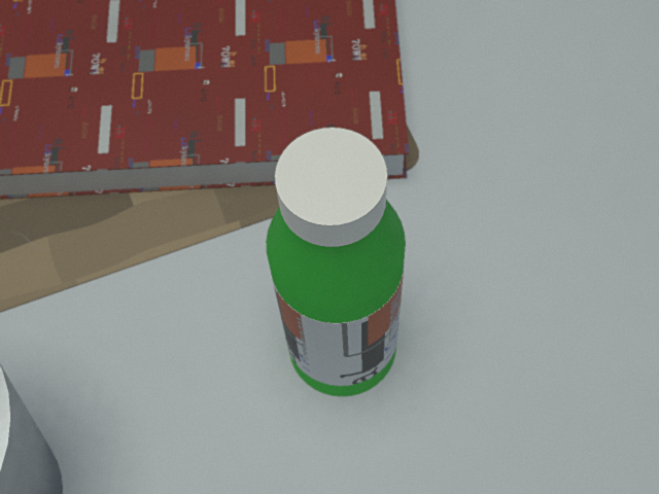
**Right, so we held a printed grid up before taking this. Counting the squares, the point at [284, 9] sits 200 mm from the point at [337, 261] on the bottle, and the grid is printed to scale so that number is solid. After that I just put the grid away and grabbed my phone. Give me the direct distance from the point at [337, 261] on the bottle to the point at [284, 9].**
Straight line: 200 mm.

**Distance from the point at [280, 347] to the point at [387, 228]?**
I get 124 mm.

